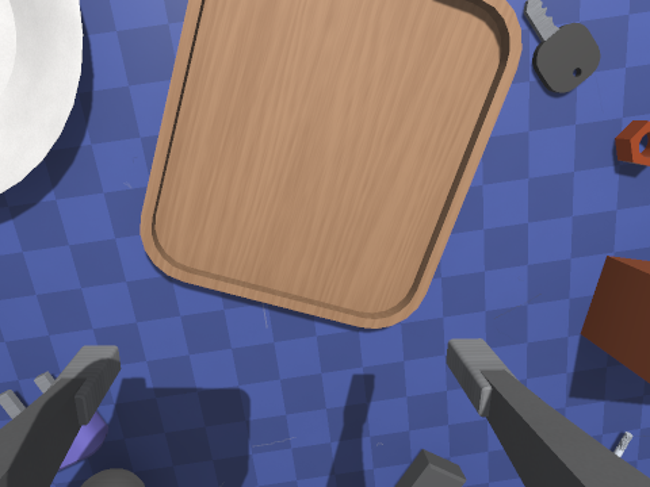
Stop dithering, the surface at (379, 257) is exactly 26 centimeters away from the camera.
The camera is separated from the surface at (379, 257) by 26 centimeters.
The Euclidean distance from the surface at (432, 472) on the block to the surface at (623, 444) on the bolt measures 12.7 centimeters.
